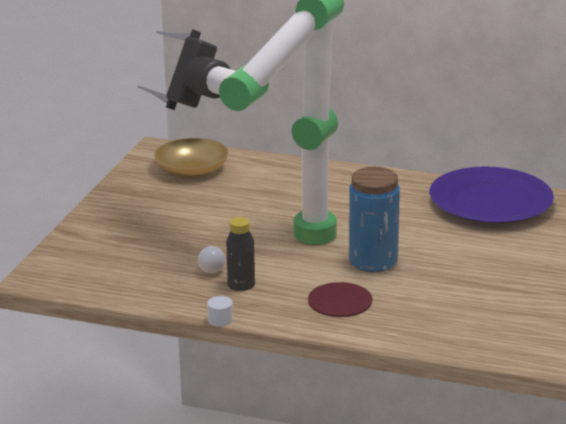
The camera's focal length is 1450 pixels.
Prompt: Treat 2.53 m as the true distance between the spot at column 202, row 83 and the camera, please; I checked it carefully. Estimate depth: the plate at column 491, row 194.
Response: That's 2.85 m.

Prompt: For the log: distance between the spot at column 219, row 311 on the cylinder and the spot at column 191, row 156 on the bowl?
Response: Straight line: 0.66 m.

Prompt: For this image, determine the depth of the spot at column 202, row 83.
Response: 2.53 m, going by the figure you gave.

